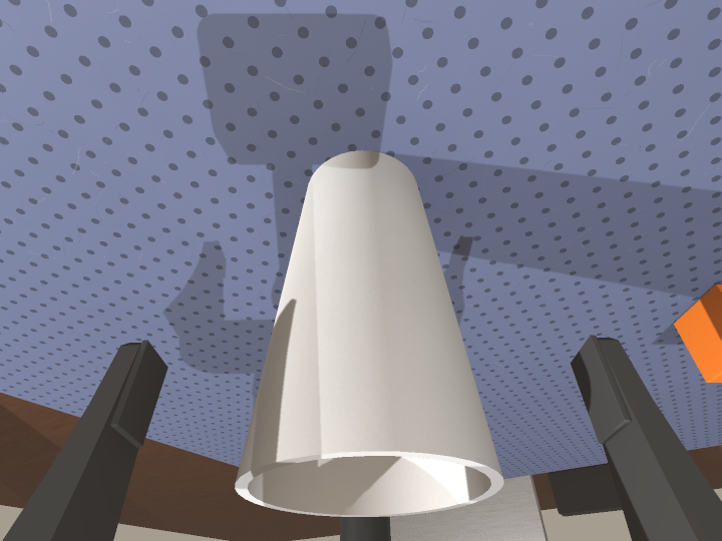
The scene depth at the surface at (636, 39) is 133 millimetres.
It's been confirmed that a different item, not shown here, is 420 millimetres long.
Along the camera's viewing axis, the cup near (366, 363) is 97 millimetres out.
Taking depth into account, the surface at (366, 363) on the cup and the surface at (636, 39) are 130 millimetres apart.
